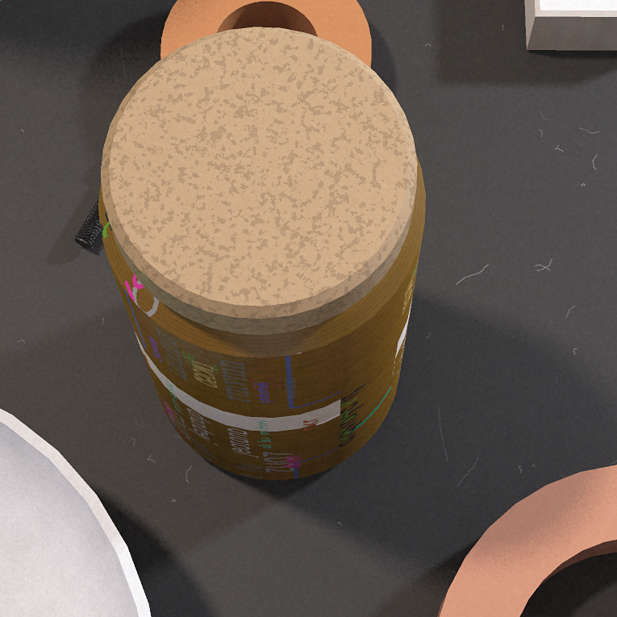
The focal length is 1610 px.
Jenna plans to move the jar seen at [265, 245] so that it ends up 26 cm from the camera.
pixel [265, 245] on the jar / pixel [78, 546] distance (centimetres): 14
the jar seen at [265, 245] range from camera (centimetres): 33
